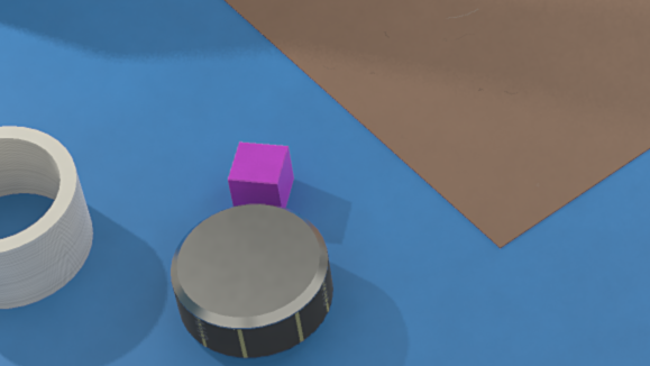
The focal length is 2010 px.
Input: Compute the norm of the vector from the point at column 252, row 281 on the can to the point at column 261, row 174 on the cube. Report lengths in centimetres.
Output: 8.1 centimeters
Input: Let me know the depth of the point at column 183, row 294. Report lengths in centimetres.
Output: 106.2 centimeters
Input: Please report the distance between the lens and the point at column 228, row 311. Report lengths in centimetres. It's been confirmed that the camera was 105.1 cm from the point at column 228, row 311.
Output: 105.1 centimeters
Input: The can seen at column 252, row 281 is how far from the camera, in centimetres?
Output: 106.3 centimeters
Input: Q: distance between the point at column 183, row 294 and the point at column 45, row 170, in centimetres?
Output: 13.4 centimeters
